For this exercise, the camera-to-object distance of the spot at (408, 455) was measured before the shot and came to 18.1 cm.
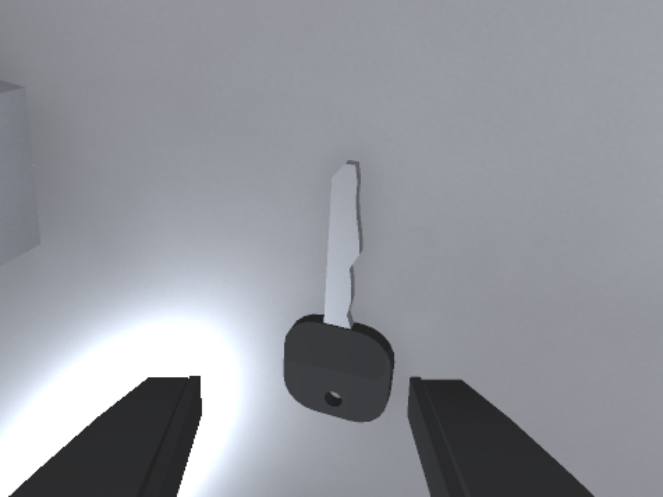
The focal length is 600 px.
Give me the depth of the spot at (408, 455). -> 18.1 cm.
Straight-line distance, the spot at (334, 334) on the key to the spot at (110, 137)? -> ~8.5 cm.
